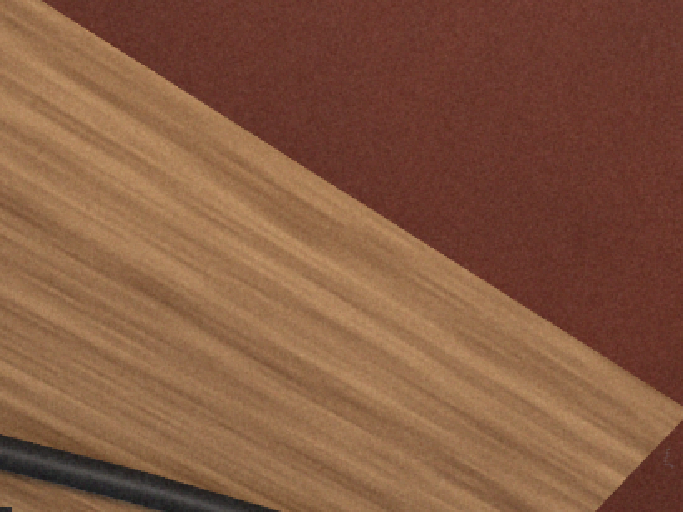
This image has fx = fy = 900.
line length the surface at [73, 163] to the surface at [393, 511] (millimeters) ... 100
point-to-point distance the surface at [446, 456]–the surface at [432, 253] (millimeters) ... 47
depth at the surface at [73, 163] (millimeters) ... 158
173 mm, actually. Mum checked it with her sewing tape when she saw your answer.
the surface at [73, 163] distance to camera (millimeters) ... 173
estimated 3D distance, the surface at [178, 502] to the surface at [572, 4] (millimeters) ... 134
